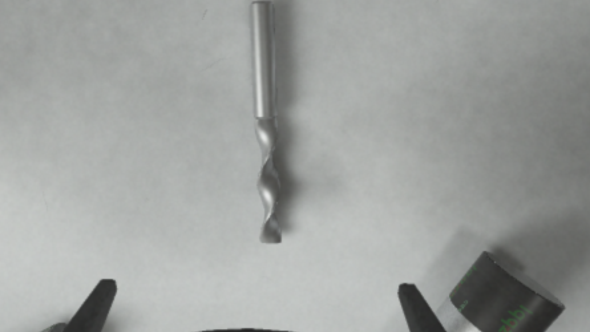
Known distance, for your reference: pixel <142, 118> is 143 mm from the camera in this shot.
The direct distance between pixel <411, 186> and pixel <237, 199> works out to 61 mm.
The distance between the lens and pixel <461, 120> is 148 mm.
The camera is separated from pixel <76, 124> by 142 mm.
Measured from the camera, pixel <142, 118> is 143 mm away.
